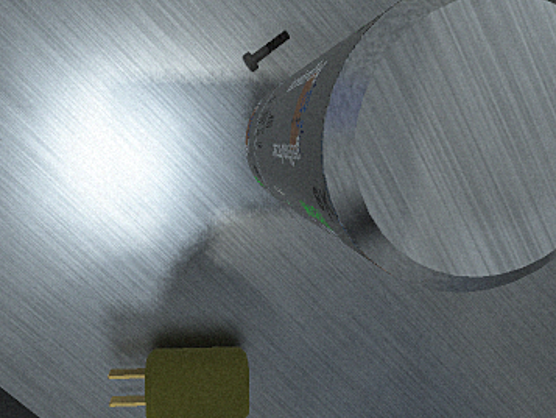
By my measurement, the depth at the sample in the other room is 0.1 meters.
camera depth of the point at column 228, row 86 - 0.207 meters
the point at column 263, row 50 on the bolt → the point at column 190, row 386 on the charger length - 0.138 meters
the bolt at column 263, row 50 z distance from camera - 0.202 meters
